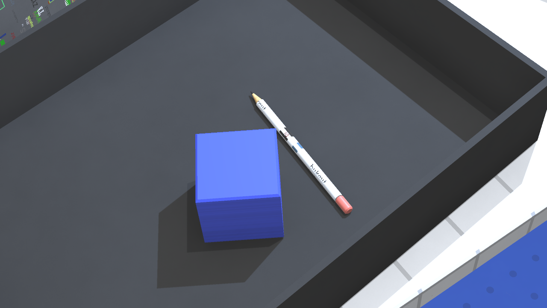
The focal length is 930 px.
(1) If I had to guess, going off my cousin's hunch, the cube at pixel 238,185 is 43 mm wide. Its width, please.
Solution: 57 mm
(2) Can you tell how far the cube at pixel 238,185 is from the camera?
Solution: 630 mm
